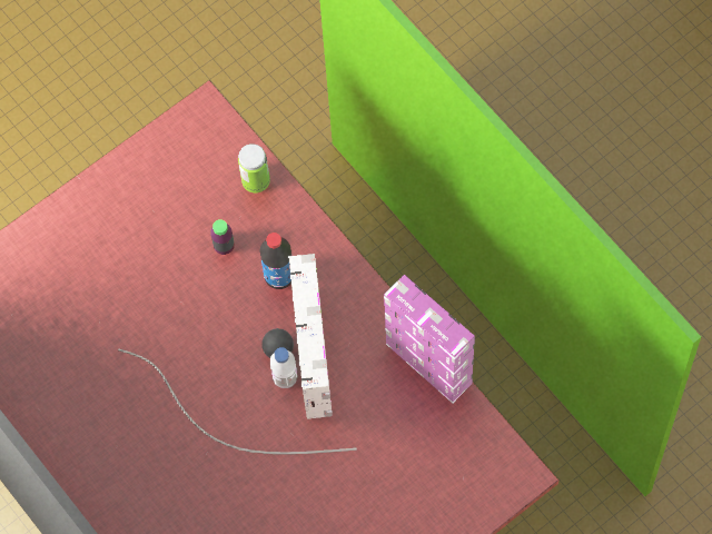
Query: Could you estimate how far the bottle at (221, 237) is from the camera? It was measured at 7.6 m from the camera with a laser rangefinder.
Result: 7.6 m
